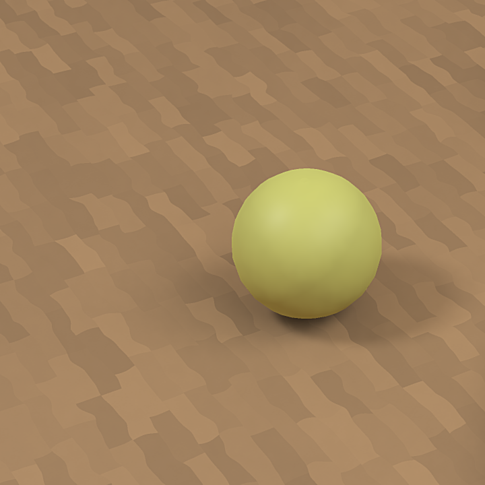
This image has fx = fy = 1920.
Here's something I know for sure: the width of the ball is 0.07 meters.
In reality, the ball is 0.07 meters wide.
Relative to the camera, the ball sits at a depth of 0.88 meters.
